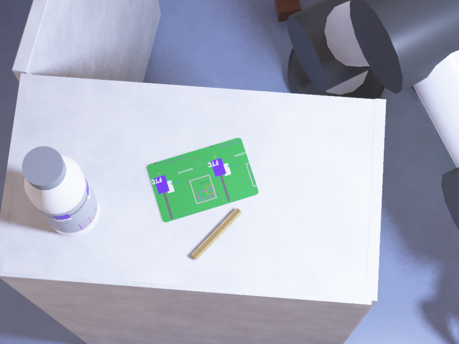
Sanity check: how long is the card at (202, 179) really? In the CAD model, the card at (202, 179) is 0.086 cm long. Roughly 0.086 meters. The 0.086 cm figure must have the wrong number or unit.
